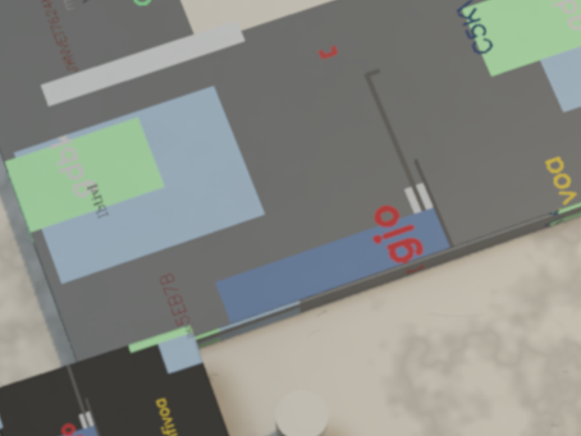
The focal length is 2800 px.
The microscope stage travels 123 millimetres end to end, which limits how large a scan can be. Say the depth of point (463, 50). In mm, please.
Roughly 994 millimetres.
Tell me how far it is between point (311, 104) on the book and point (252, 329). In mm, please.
Roughly 84 millimetres.
